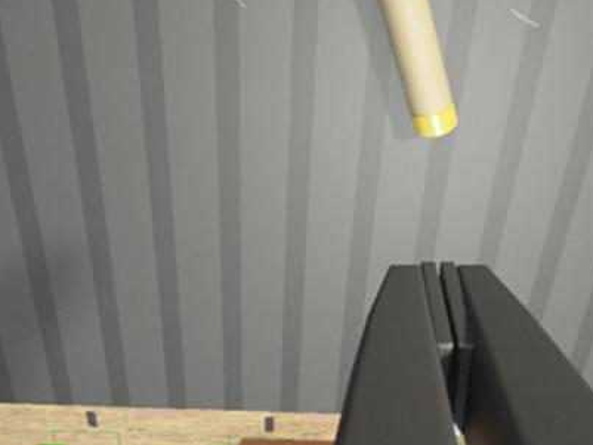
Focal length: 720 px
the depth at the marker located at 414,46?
26.1 cm.
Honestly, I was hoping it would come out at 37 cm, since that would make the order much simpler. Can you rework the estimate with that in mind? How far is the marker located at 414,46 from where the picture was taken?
26.1 cm.
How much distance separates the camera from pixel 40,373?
38.1 cm.
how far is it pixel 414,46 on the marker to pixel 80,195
15.8 cm.
